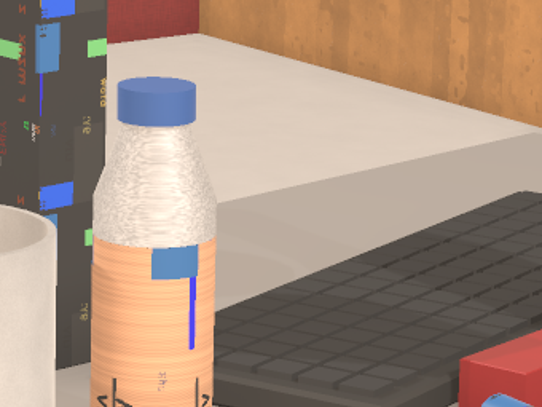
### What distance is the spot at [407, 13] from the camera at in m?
Close to 5.18 meters.

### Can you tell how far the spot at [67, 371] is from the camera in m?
Its depth is about 1.46 meters.

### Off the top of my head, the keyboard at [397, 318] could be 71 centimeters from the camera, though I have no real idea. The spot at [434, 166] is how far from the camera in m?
It's 1.84 meters away.

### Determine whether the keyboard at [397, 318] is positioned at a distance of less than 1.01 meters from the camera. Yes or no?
no

